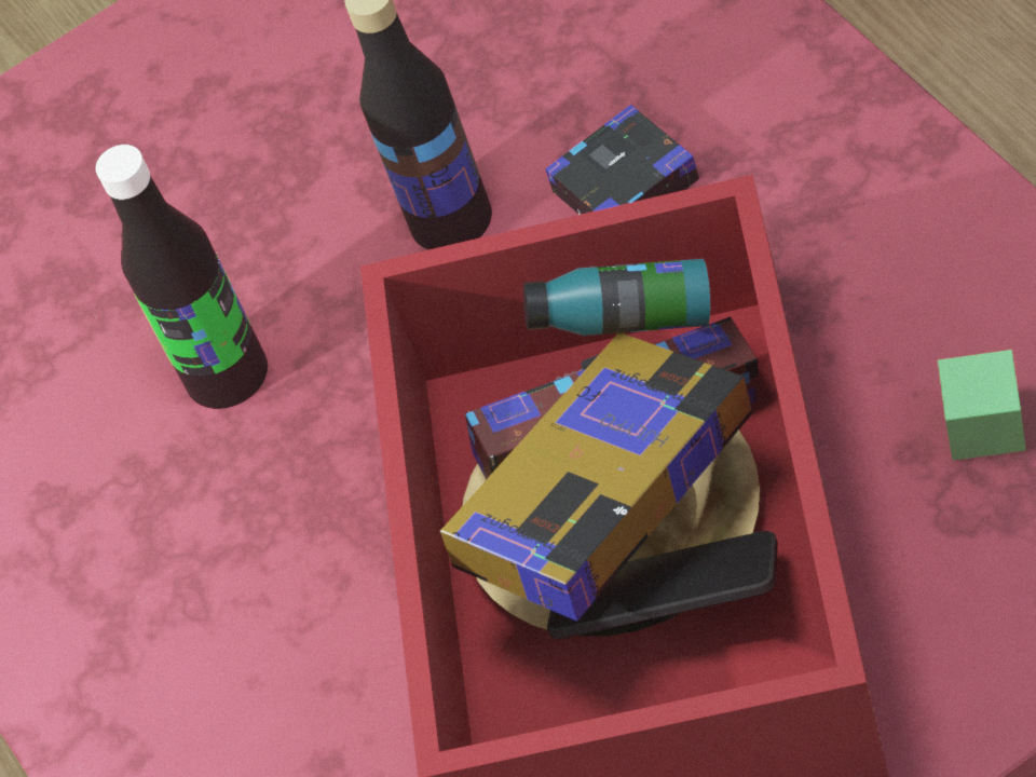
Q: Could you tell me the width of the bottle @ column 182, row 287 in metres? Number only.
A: 0.06
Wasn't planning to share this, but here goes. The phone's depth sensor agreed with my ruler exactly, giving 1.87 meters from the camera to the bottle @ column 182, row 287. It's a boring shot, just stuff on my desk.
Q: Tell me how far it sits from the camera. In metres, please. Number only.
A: 1.87
